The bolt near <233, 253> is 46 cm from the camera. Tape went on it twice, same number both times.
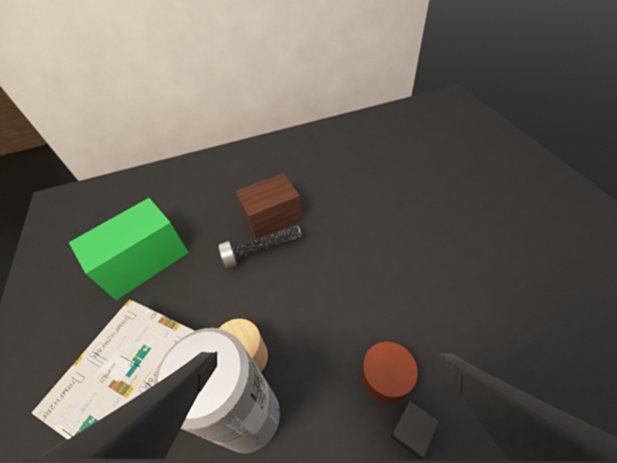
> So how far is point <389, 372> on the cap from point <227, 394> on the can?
About 19.6 cm
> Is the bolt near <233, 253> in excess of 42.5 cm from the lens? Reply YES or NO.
YES
